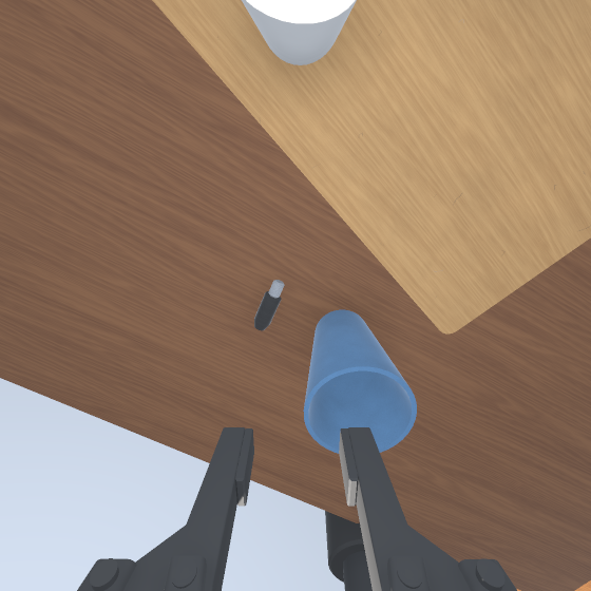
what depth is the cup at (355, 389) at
0.244 m.
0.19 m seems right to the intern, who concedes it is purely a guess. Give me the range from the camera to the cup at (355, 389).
0.244 m.
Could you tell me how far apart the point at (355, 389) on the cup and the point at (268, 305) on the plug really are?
0.096 m.
